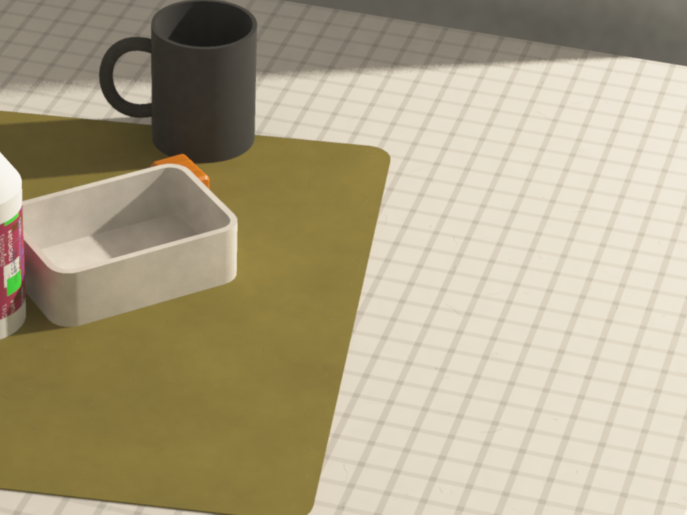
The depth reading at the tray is 1.78 m.
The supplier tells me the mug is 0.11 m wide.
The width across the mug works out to 0.11 m.
